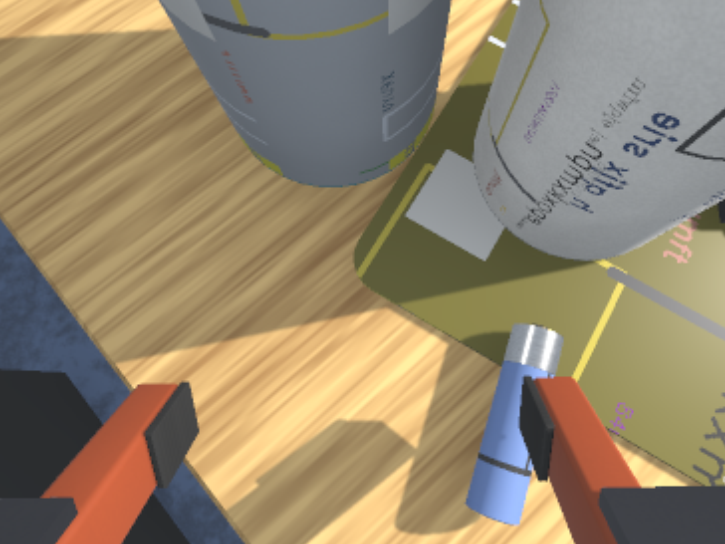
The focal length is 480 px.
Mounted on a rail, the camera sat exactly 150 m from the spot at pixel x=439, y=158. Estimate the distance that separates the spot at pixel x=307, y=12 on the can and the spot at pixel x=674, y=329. 131 mm
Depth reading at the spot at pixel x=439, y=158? 150 m can't be right. It looks like about 154 mm.
